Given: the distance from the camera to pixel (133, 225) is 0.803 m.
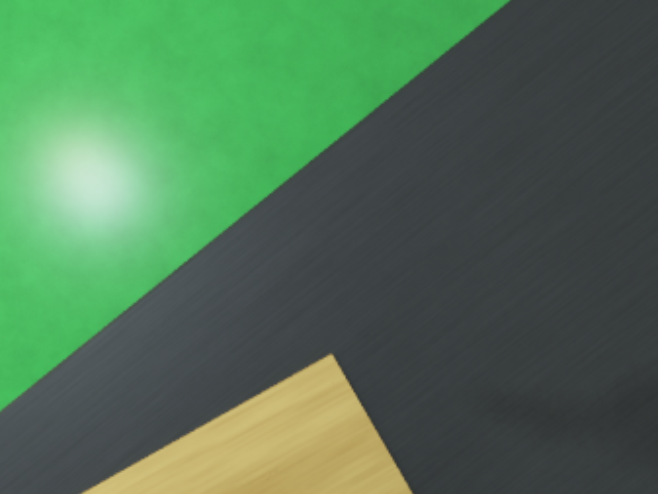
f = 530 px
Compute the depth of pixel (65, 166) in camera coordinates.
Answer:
The z-distance from the camera to pixel (65, 166) is 0.783 m.
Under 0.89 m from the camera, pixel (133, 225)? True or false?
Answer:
true
